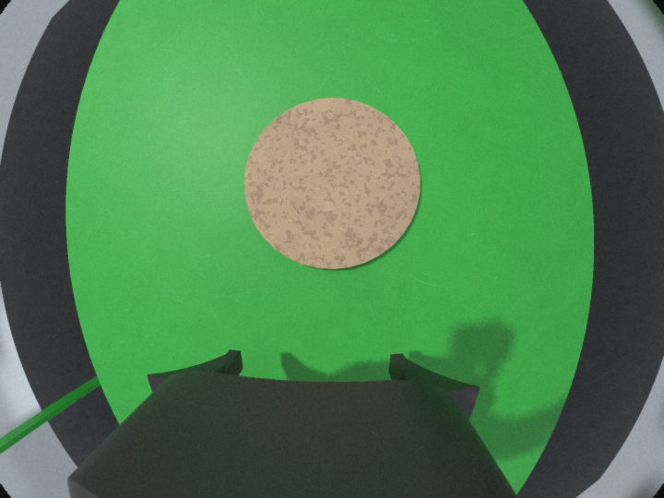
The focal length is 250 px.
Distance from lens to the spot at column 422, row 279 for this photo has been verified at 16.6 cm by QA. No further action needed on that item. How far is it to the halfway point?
8.3 cm
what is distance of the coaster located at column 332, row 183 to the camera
15.9 cm
